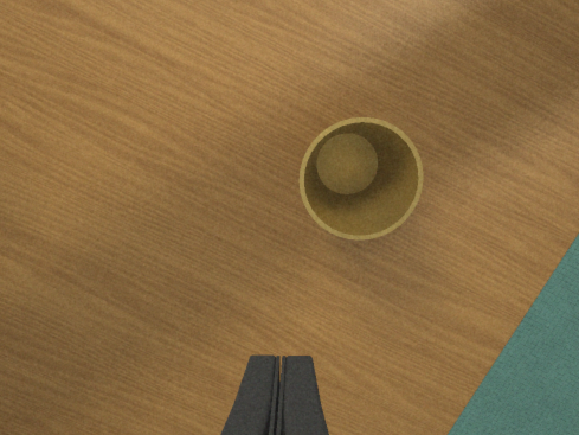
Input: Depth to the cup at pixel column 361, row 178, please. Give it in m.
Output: Close to 0.364 meters.
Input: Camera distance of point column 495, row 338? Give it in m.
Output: The camera is 0.399 meters from point column 495, row 338.
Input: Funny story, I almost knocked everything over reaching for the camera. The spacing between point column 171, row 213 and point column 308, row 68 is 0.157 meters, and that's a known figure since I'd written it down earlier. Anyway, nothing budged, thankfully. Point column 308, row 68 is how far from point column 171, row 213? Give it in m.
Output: I'll go with the given 0.157 meters.
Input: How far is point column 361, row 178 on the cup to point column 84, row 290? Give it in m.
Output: I get 0.246 meters.
